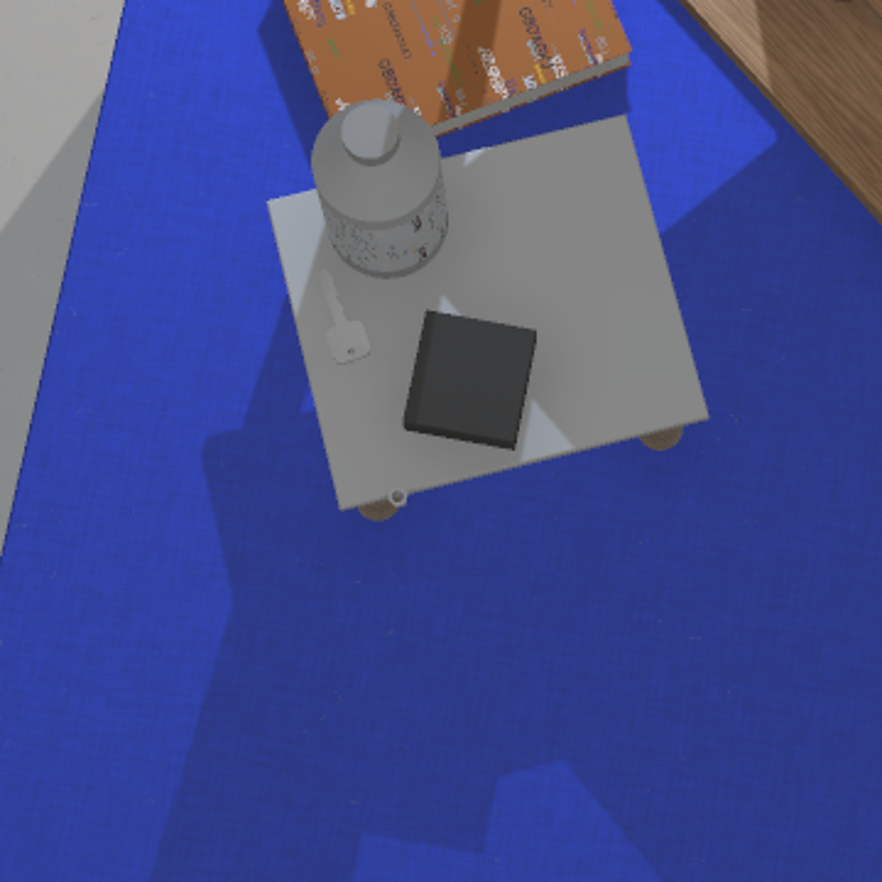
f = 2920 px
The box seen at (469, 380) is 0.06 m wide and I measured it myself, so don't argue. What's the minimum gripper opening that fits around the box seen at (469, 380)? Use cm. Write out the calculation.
True size ~ 6.0 cm (given)
There's nothing to calculate: the width is 6.0 cm.
